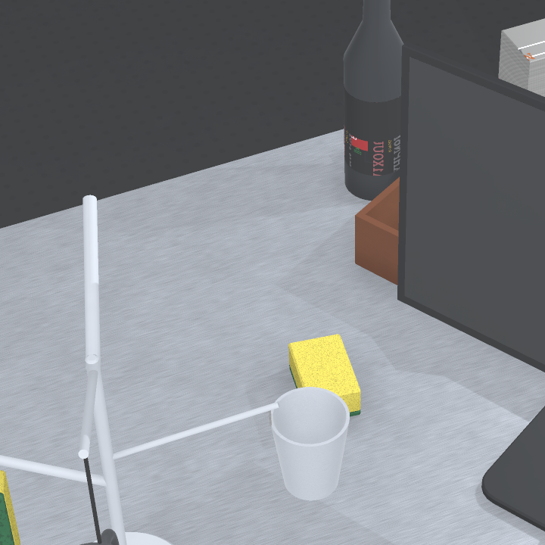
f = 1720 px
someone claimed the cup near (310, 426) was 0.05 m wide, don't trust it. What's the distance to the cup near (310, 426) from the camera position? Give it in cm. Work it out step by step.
Real size ≈ 6.1 cm
Endpoints: (275, 443), (344, 443)
Size in pixels = 344 - 275 = 69 px
Depth = focal length * real size / size in pixels = 1720 * 6.1 / 69 = 152.1 cm
